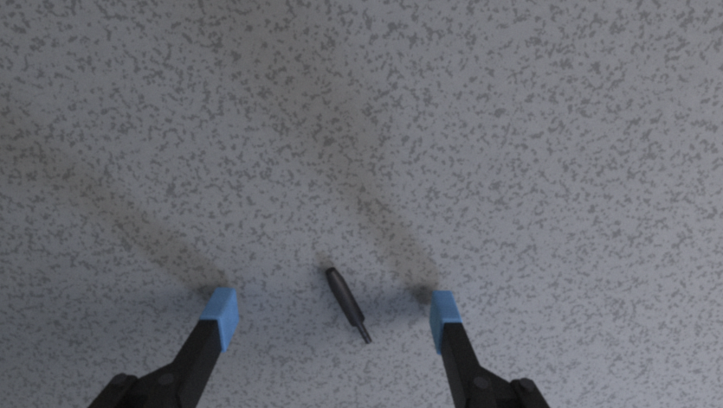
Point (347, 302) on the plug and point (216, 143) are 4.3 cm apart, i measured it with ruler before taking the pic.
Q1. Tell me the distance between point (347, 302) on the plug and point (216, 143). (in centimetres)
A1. 4.3 centimetres.

